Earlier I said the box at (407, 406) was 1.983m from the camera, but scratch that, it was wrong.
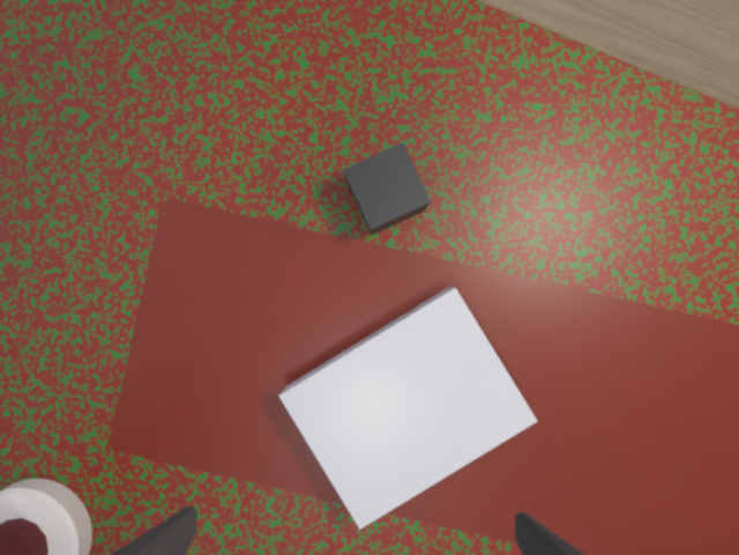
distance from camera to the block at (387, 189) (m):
0.344
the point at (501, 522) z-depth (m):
0.387
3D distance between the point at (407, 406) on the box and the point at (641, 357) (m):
0.193
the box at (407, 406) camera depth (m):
0.356
